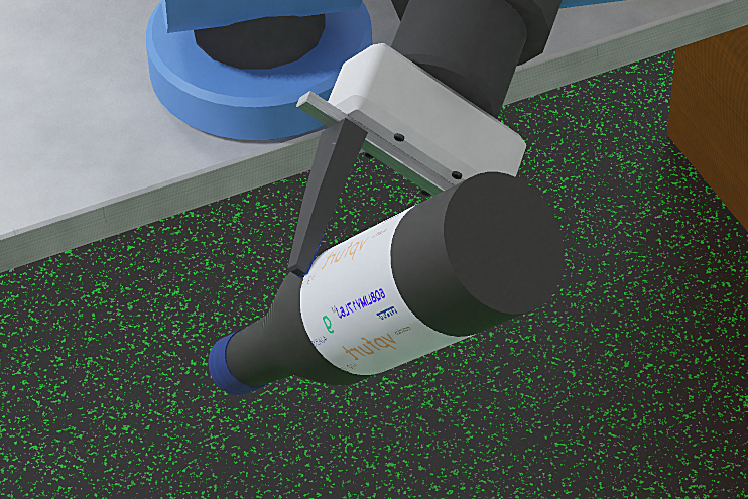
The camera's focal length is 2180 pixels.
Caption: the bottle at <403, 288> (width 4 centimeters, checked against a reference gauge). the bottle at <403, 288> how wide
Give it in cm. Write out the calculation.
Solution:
True size = 4.0 cm (your figure)
There's nothing to calculate: the width is 4.0 cm.
